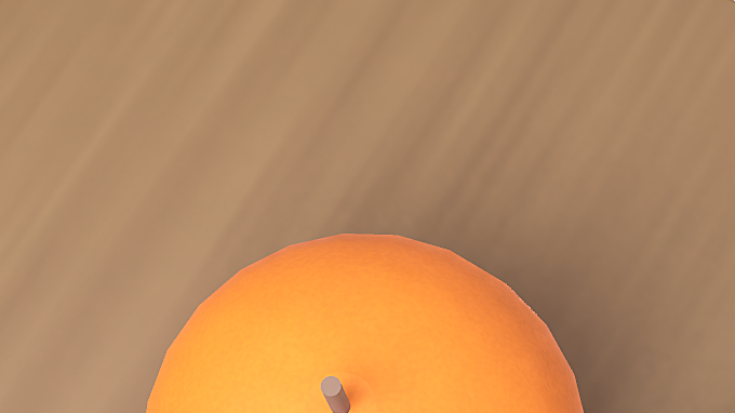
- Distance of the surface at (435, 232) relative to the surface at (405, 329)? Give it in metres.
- They're about 0.064 m apart.
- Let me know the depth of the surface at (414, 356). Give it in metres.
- Looks like 0.237 m.
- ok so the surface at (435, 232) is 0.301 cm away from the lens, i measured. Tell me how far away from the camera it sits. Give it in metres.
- I think there's been a mix-up: it looks like 0.301 m, not 0.301 cm.
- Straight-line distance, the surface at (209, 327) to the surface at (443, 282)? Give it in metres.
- I'd say 0.032 m.
